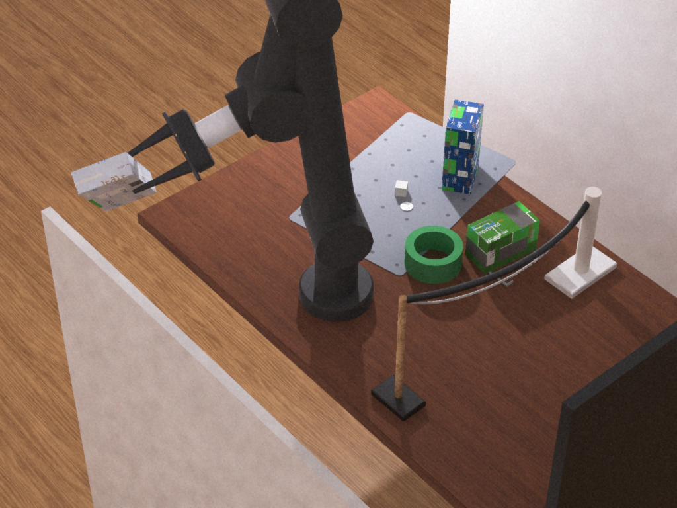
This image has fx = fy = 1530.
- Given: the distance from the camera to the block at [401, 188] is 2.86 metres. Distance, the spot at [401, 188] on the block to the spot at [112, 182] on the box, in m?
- 0.73 metres
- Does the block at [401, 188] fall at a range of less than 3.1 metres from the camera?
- yes
